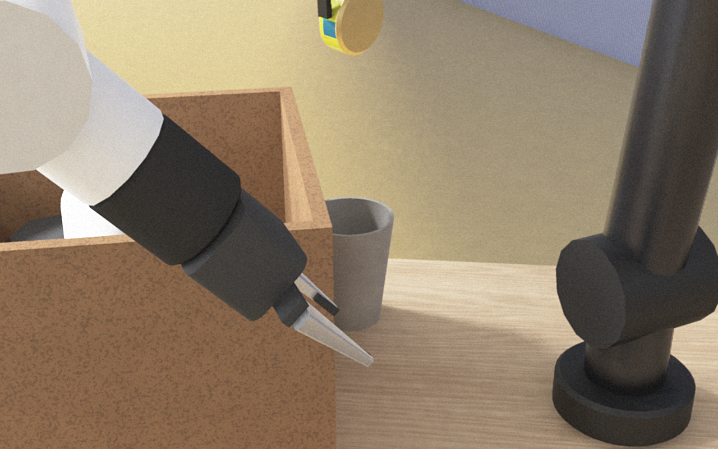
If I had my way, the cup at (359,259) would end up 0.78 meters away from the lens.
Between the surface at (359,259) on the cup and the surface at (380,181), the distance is 2.026 meters.
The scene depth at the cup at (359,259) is 0.92 meters.
